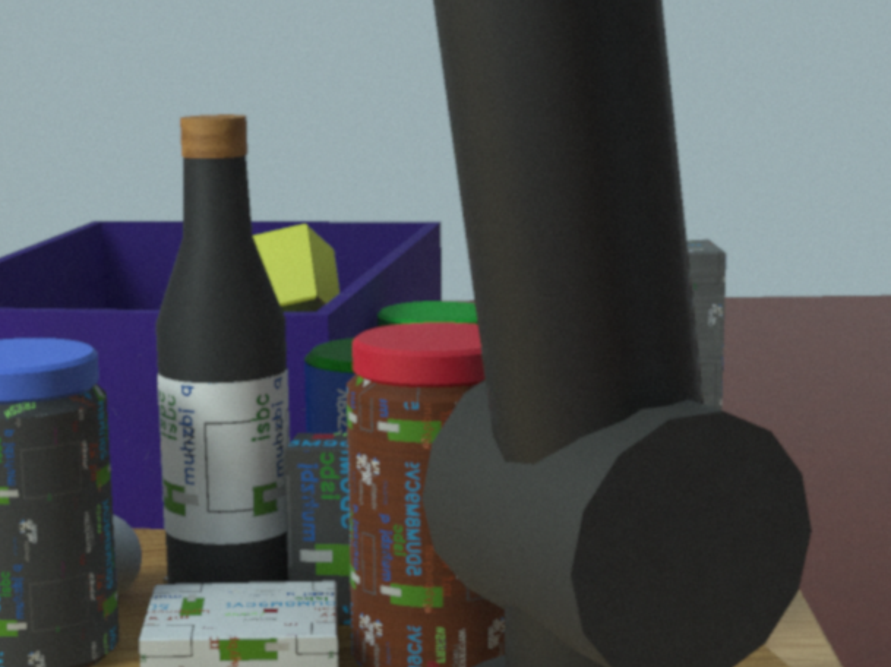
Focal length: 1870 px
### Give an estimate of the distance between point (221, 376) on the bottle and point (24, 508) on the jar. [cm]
11.4 cm.

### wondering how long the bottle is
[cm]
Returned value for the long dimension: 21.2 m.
That 21.2 m doesn't fit this picture. I'd estimate 21.2 cm.

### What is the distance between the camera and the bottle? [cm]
83.7 cm.

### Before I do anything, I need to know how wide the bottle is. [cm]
5.8 cm.

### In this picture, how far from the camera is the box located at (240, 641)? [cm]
77.1 cm.

